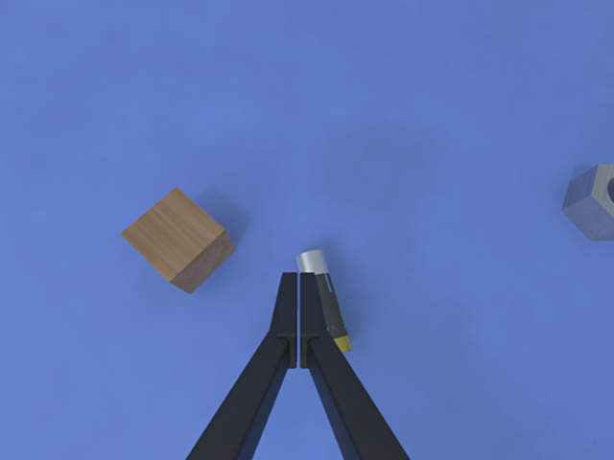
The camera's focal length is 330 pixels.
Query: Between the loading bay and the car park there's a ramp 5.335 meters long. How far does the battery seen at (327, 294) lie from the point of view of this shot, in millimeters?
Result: 154 millimeters
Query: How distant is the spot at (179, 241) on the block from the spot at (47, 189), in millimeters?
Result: 100 millimeters
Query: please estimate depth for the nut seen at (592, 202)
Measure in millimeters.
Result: 175 millimeters
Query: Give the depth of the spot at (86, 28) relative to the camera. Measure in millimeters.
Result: 222 millimeters
